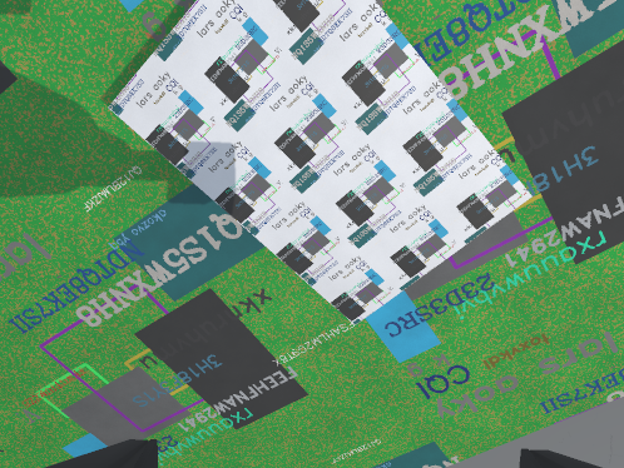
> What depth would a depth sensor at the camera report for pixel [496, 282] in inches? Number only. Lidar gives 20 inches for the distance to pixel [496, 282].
20
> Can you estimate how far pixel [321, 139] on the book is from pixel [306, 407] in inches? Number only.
14.6
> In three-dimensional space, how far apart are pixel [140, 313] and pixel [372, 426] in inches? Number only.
13.2
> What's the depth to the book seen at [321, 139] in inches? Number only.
15.5
